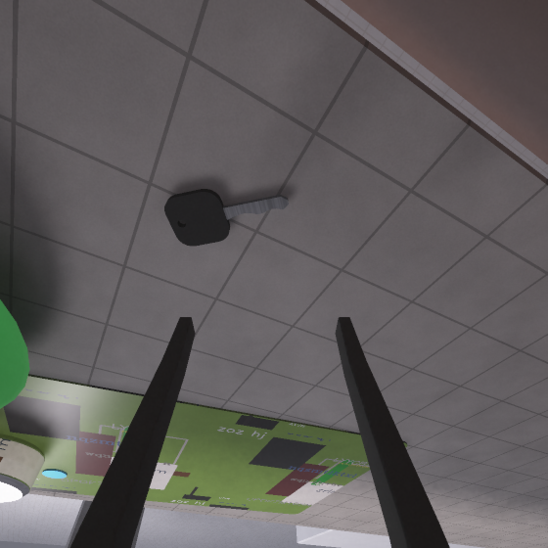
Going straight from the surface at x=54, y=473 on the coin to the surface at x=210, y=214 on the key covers 39 cm.
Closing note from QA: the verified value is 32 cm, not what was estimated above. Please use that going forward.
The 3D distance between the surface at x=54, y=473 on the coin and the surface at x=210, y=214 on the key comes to 32 cm.
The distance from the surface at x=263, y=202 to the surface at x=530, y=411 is 26 cm.
